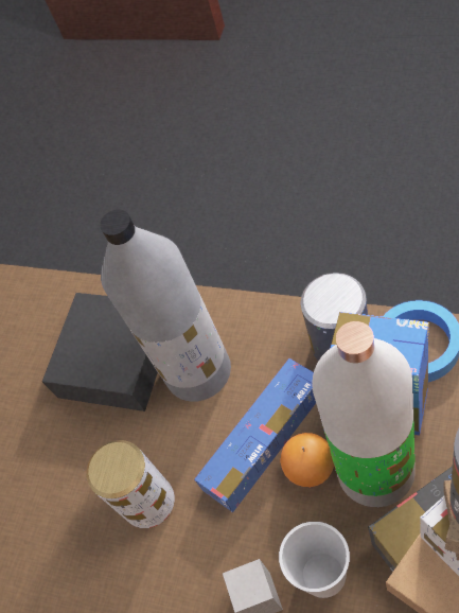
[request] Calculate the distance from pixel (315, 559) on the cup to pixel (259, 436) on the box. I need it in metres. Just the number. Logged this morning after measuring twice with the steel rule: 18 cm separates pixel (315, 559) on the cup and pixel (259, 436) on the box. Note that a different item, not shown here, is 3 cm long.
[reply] 0.18
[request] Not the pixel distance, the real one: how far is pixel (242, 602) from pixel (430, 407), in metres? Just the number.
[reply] 0.38
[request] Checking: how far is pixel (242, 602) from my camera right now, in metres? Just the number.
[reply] 0.924
